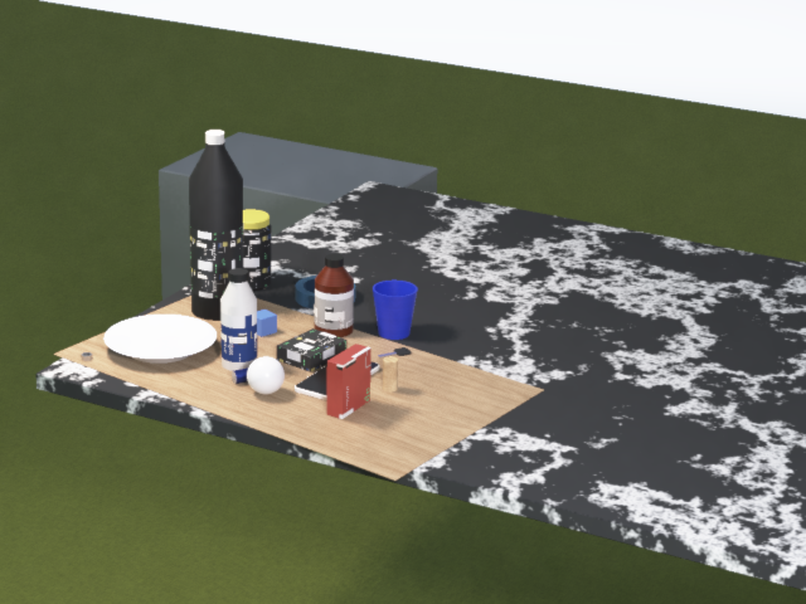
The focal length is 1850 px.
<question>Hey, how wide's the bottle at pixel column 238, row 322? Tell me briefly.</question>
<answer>0.05 m wide.</answer>
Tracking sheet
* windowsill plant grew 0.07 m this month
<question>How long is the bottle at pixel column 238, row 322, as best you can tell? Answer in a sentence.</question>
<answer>That's around 0.16 m.</answer>
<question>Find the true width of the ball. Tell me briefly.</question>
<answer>Roughly 0.05 m.</answer>
